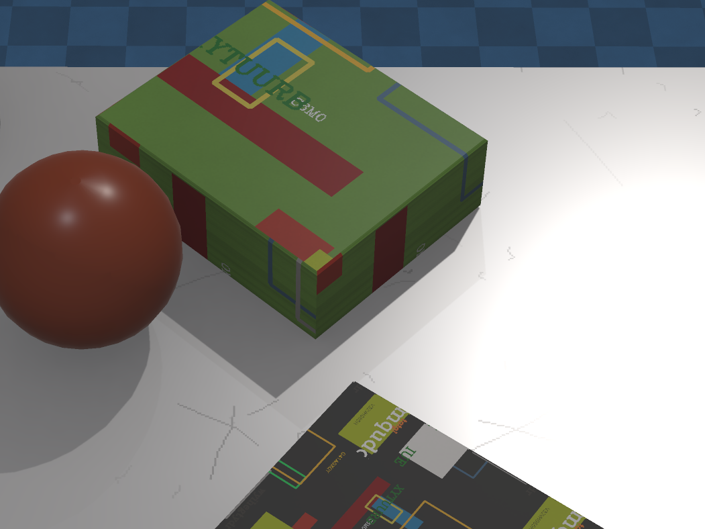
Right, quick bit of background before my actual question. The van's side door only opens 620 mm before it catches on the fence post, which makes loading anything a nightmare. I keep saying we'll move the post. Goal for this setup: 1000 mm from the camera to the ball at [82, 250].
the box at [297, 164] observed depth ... 590 mm.
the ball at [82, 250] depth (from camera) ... 539 mm.
